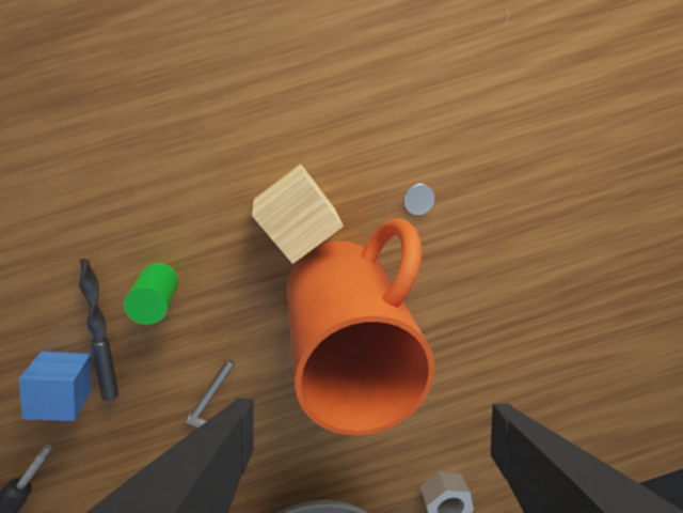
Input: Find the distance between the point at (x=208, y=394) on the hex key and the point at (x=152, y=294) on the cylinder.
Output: approx 104 millimeters
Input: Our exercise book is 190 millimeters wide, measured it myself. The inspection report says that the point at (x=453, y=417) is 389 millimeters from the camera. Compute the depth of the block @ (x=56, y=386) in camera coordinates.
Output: That's 292 millimeters.
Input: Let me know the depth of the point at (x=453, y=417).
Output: 389 millimeters from the camera.
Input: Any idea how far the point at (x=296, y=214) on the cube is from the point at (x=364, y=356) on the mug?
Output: I get 105 millimeters.
